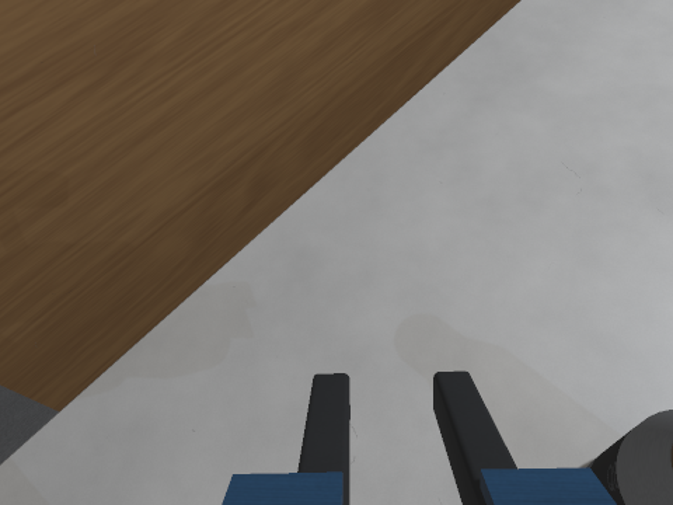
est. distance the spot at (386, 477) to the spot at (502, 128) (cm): 24
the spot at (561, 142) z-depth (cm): 34
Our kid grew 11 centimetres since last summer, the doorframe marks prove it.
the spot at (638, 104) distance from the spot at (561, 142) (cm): 6
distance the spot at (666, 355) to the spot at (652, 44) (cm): 25
